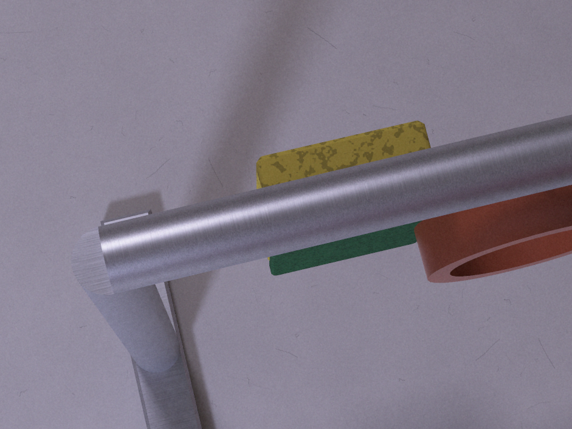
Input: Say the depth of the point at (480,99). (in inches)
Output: Approx. 36.4 inches.
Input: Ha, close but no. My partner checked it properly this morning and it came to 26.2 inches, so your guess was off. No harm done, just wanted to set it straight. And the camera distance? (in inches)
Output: 26.2 inches.
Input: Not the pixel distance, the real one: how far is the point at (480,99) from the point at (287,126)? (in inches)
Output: Approx. 3.3 inches.
